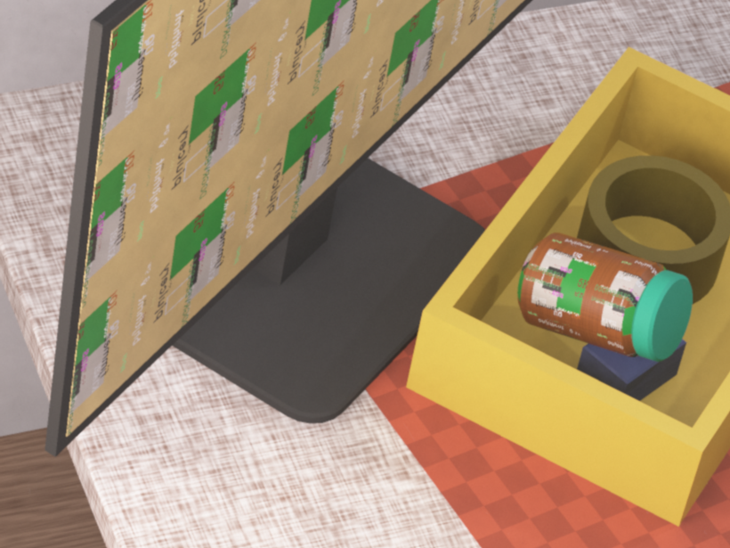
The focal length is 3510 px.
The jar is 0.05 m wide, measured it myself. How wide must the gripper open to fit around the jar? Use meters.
0.05 m.
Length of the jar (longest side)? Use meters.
0.09 m.
